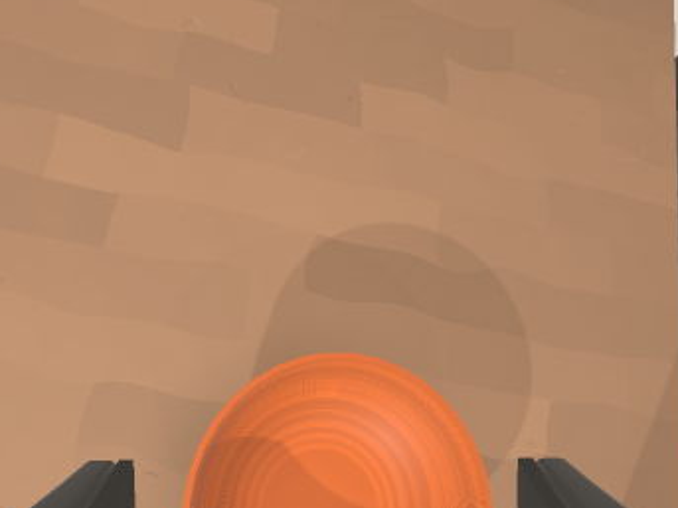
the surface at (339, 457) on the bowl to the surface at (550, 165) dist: 9 inches
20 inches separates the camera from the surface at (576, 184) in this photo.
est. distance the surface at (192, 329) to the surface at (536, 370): 8 inches
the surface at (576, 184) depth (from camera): 20 inches
